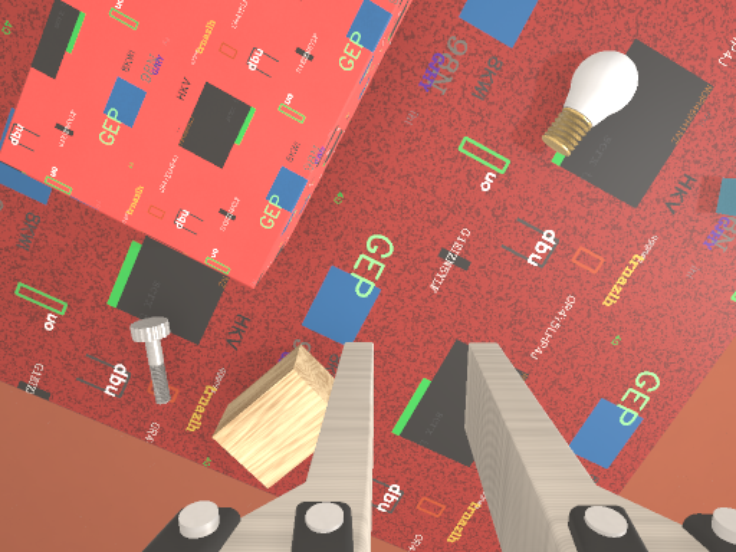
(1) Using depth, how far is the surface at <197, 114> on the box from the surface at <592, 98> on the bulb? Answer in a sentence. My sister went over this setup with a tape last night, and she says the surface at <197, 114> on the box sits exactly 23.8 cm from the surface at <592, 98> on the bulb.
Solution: I get 23.8 cm.
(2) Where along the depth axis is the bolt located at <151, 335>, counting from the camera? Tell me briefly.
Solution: 35.8 cm.
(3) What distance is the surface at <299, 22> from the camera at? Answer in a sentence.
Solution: That's 21.6 cm.
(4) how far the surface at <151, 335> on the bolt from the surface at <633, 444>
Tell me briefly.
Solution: 39.1 cm
